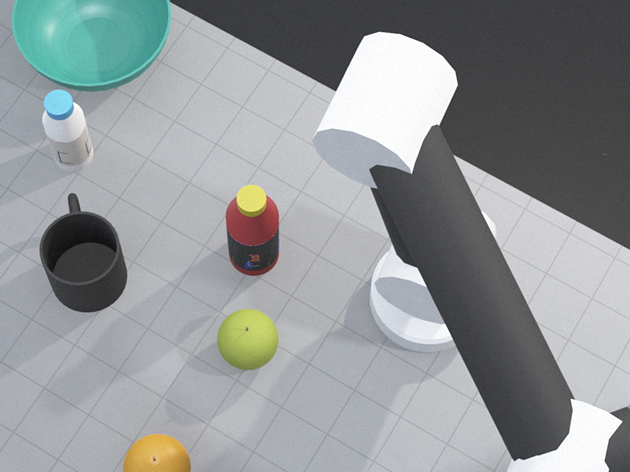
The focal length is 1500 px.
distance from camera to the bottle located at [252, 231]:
5.1 ft
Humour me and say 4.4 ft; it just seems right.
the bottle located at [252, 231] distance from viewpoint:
5.1 ft
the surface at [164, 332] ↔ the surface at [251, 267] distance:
0.4 ft
